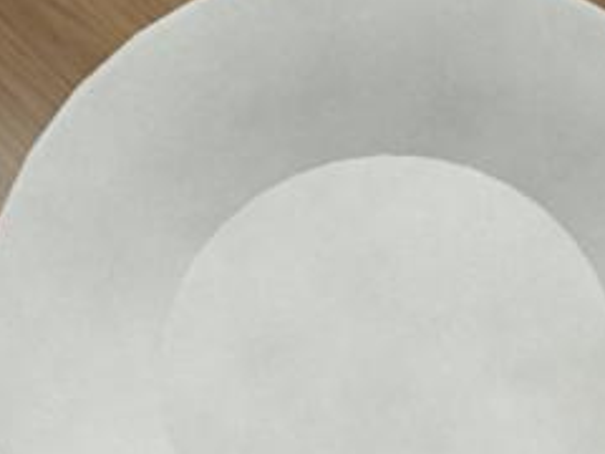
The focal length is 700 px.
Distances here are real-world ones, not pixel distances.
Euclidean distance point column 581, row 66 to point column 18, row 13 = 143 millimeters
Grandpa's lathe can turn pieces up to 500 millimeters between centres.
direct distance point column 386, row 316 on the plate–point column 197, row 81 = 72 millimeters
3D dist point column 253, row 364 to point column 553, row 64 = 103 millimeters
